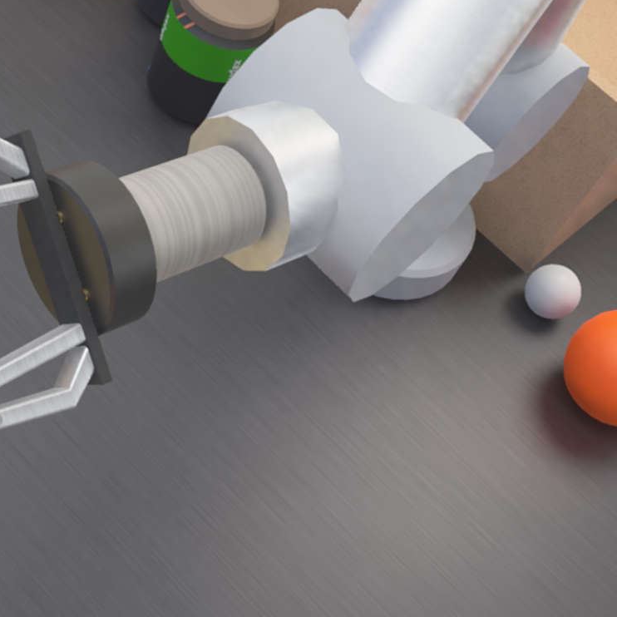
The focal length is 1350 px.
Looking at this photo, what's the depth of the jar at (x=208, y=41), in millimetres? It's roughly 949 mm from the lens.
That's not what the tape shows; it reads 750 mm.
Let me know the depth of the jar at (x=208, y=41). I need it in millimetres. The depth is 750 mm.
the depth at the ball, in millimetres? 766 mm from the camera.
